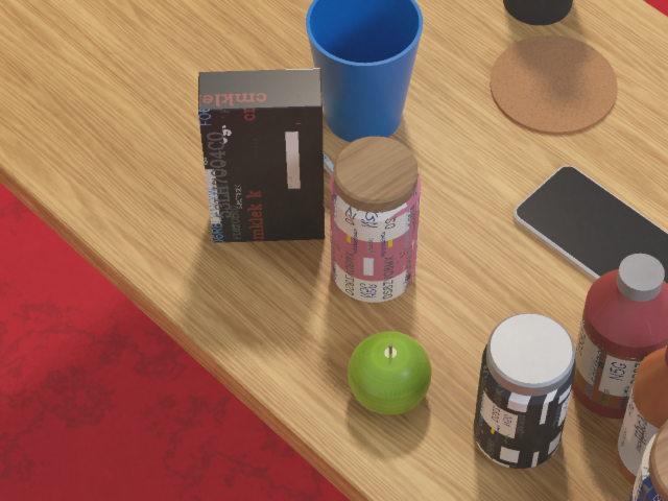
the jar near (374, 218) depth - 118 centimeters
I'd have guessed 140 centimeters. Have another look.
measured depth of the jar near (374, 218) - 118 centimeters
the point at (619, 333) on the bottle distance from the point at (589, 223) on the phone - 19 centimeters
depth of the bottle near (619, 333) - 113 centimeters
